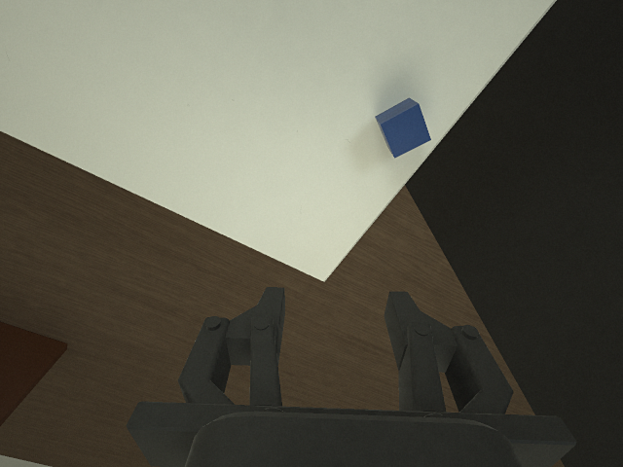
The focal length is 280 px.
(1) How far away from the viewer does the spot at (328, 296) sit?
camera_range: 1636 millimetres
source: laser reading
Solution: 1636 millimetres
